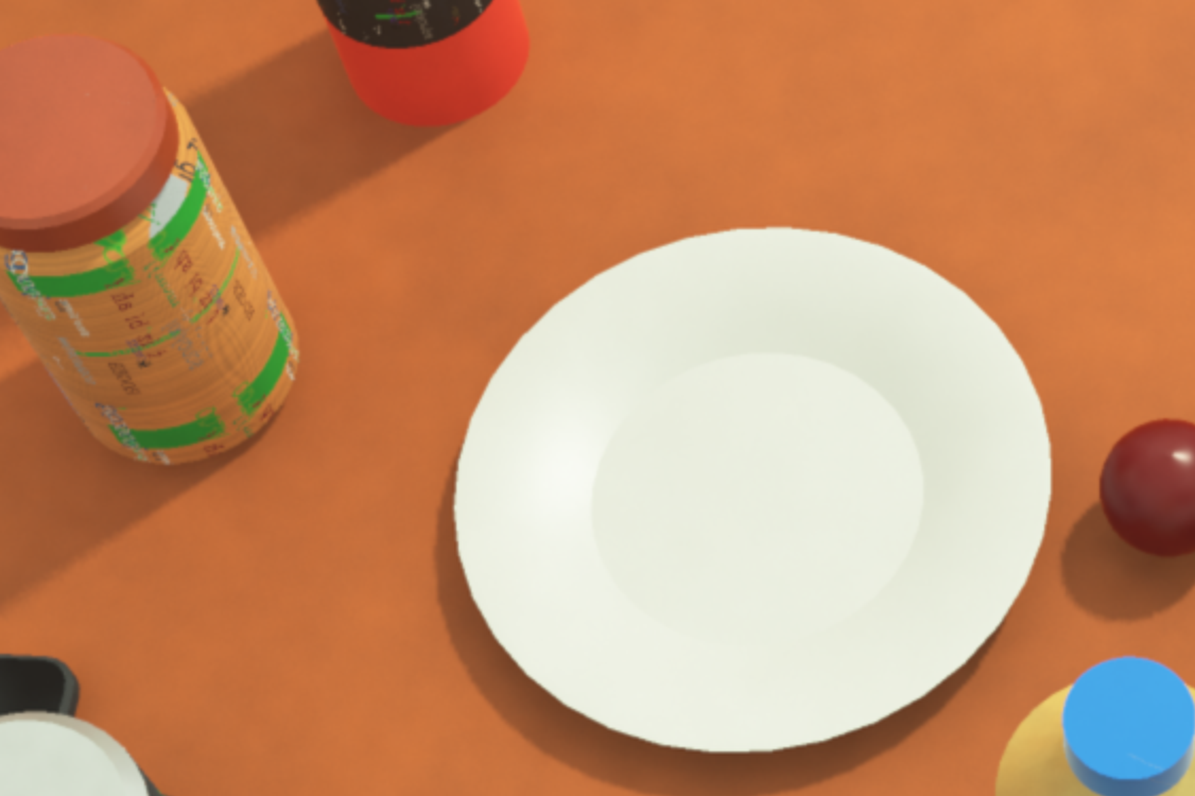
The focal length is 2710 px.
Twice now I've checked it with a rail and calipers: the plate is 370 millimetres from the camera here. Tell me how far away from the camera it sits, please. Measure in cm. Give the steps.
Depth = 37.0 cm (your figure)
So the depth is 37.0 cm.
